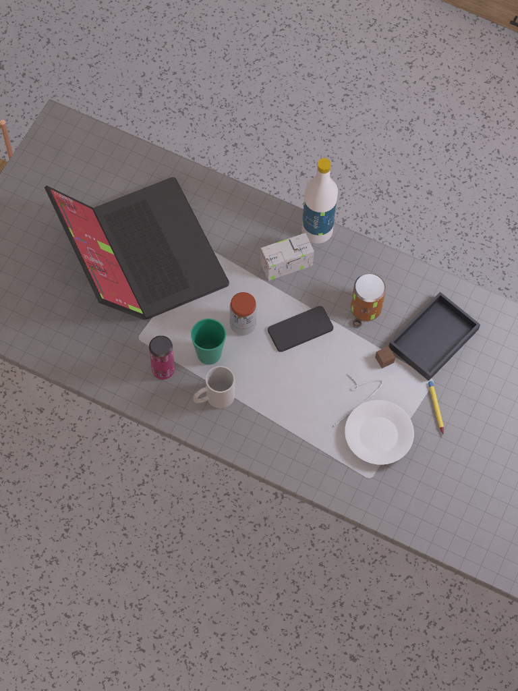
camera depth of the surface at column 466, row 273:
4.57 m
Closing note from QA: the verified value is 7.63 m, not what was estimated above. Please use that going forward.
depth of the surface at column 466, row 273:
7.63 m
